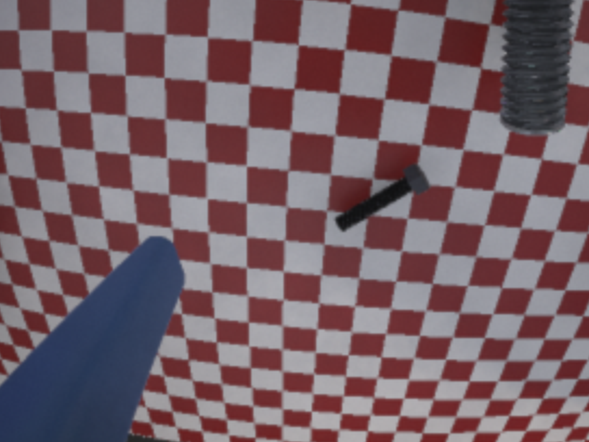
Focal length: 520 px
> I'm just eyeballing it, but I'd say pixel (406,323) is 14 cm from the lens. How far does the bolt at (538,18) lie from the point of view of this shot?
8.9 cm
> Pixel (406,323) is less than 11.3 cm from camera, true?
no
